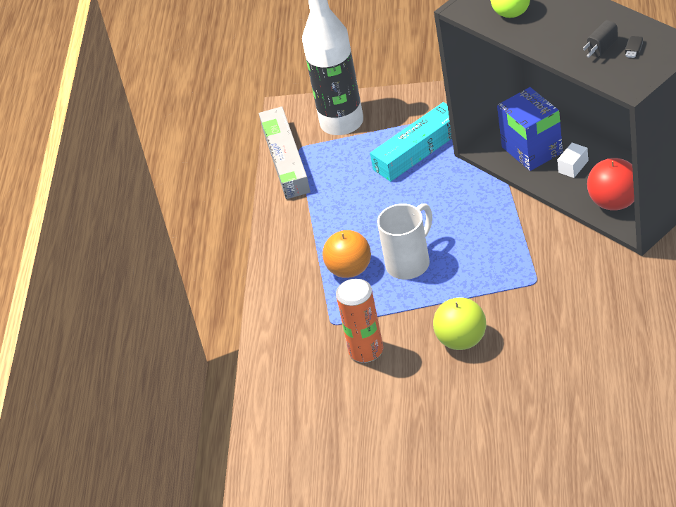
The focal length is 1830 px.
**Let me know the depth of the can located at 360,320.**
2.67 m, roughly.

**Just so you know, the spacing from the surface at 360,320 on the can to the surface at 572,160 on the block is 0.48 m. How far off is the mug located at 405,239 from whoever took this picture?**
The depth is 2.73 m.

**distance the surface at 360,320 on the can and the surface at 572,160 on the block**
The answer is 0.48 m.

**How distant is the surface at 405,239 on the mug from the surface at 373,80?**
I get 1.54 m.

